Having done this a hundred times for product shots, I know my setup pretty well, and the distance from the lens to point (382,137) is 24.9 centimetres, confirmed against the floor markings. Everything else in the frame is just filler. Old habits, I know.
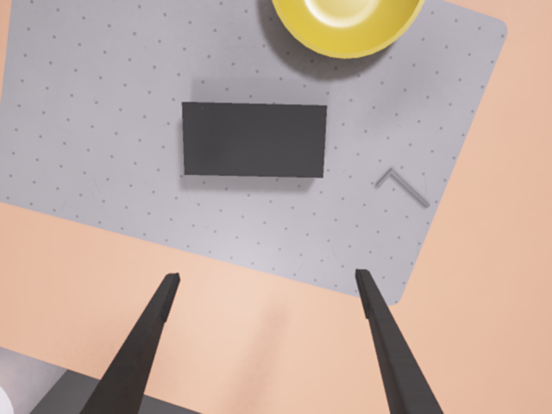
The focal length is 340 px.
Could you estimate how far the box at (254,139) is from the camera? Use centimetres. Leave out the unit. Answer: 22.4
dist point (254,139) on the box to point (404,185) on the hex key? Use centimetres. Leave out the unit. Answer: 11.7
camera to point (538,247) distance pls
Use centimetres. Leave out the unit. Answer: 26.9
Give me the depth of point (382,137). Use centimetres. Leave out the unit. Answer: 24.9
